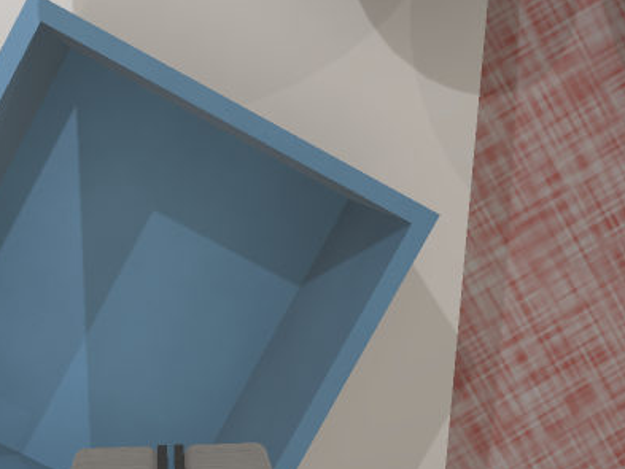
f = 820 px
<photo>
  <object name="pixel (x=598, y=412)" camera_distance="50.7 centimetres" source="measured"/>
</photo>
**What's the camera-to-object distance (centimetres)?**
50.7 centimetres.

